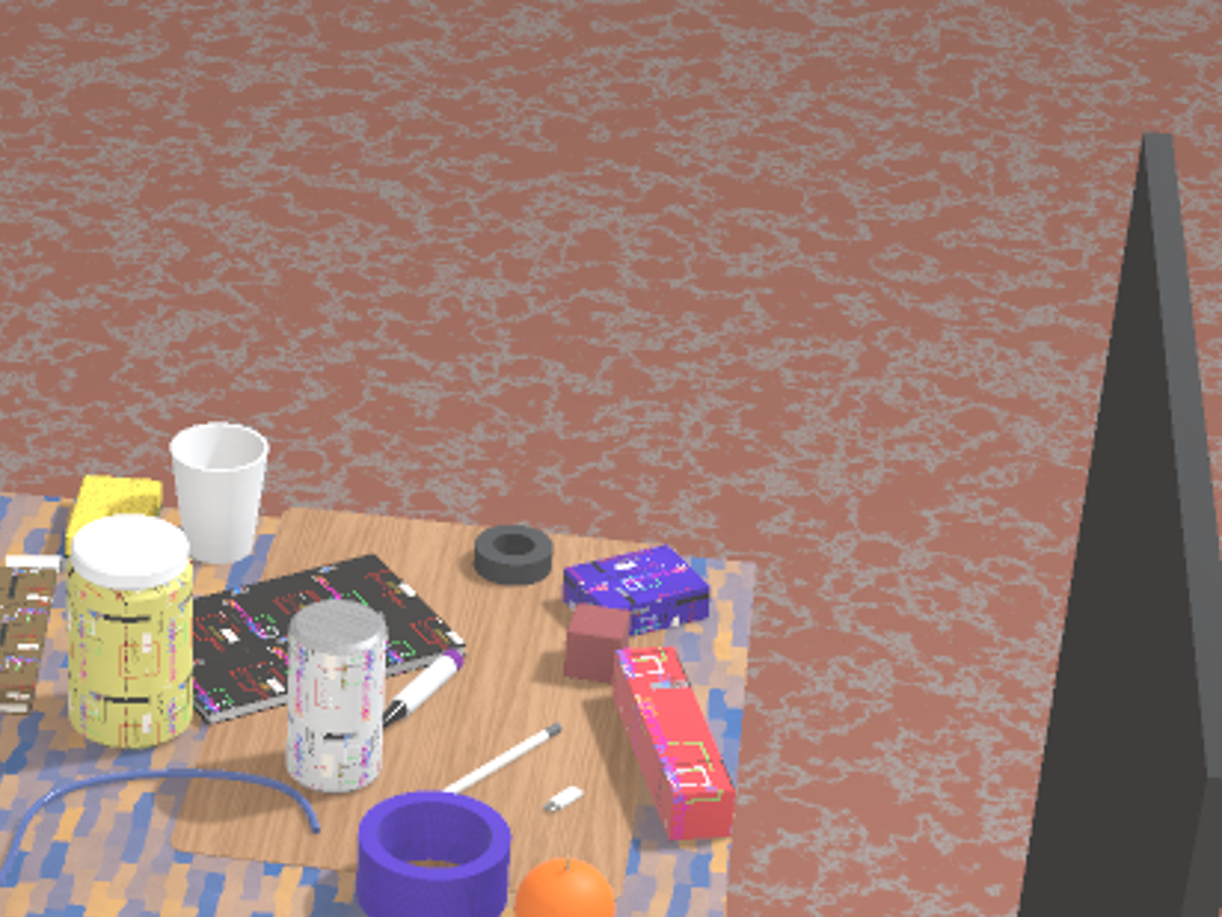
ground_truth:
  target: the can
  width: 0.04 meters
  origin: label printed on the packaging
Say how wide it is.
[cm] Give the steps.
Physical size ≈ 4.0 cm (as stated)
There's nothing to calculate: the width is 4.0 cm.
